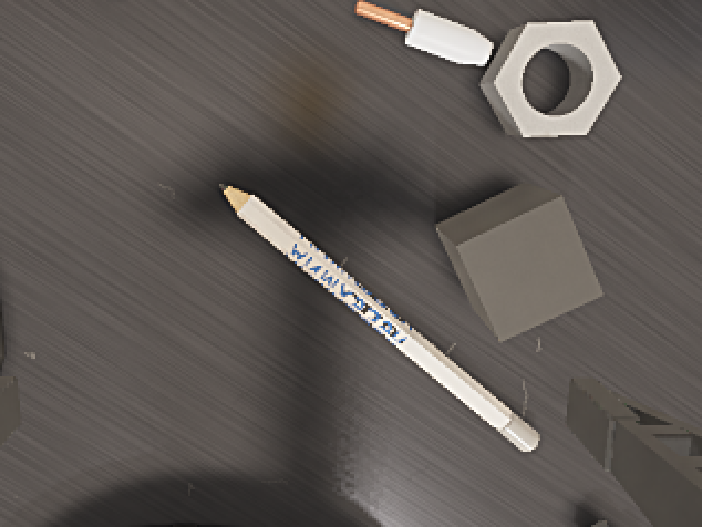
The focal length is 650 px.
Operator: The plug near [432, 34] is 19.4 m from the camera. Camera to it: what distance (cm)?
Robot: About 19.4 cm, going by the photo. Is 19.4 m a typo?
